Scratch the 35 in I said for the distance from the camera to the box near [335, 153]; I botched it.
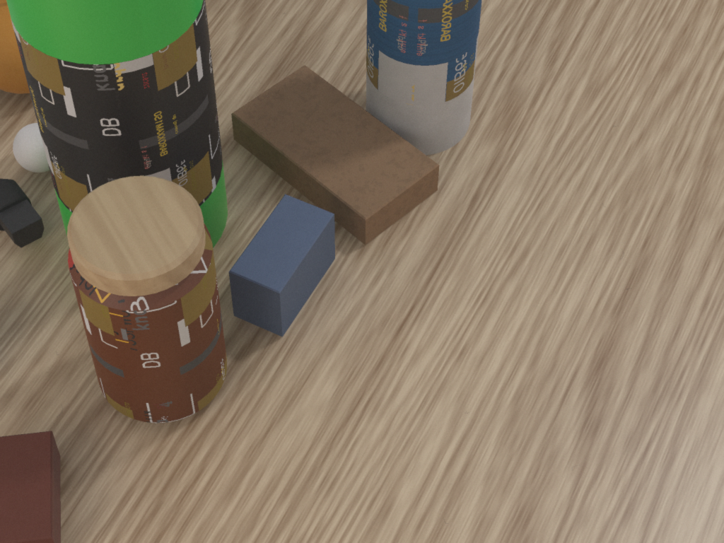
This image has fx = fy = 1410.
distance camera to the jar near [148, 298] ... 23.7 in.
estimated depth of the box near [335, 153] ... 29.9 in.
